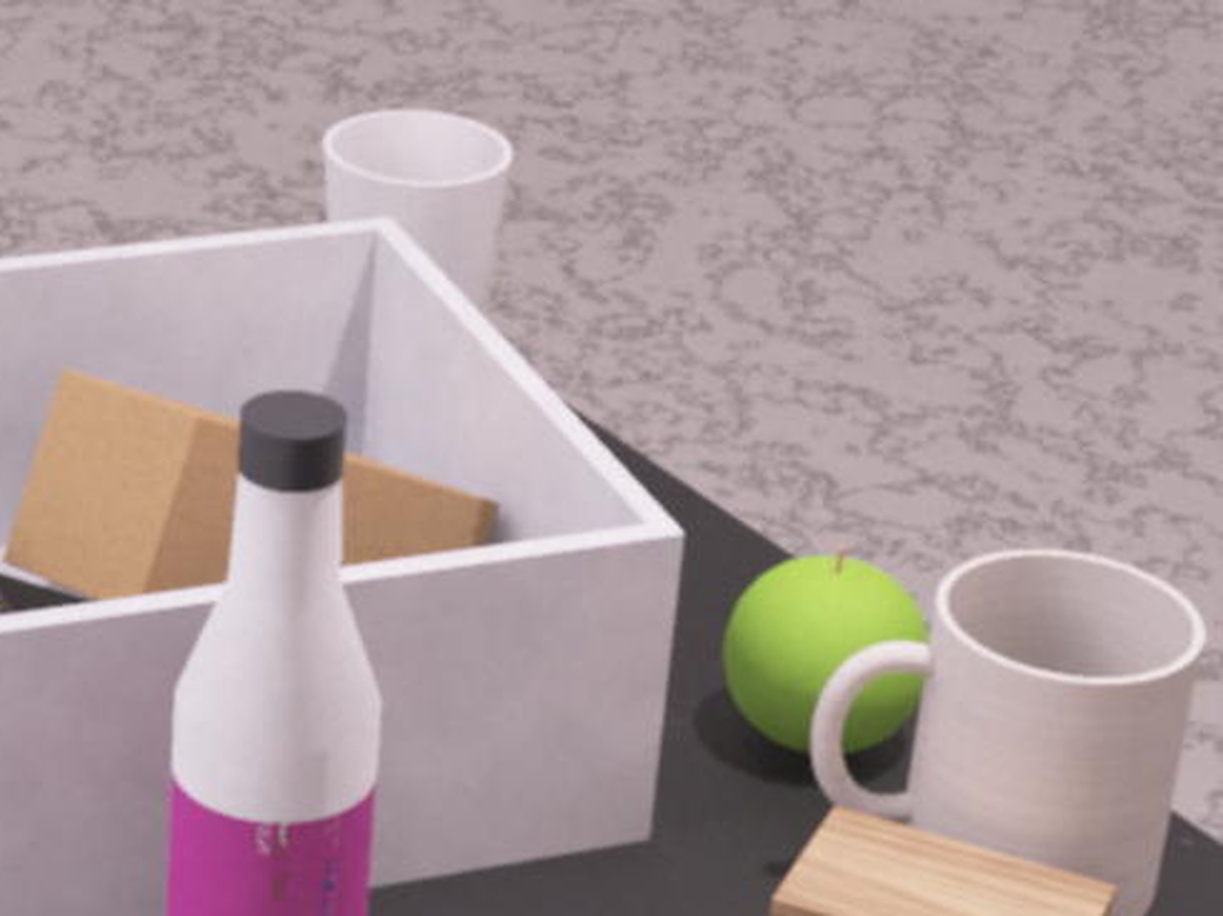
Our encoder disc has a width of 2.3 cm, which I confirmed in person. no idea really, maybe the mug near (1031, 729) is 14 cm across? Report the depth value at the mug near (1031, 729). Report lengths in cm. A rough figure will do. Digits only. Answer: 120
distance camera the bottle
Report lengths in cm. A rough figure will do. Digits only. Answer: 107
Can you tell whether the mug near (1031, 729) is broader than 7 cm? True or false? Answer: true
